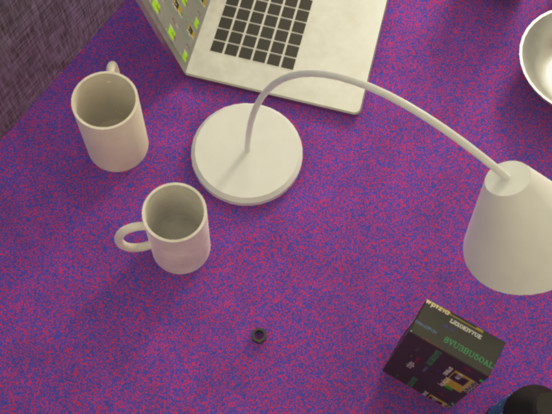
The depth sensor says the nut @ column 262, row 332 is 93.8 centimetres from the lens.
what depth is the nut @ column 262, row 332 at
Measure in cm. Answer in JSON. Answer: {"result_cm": 93.8}
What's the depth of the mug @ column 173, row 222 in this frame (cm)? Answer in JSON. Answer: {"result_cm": 98.7}
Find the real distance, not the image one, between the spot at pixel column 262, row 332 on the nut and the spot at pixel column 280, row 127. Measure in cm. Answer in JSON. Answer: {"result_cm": 24.7}
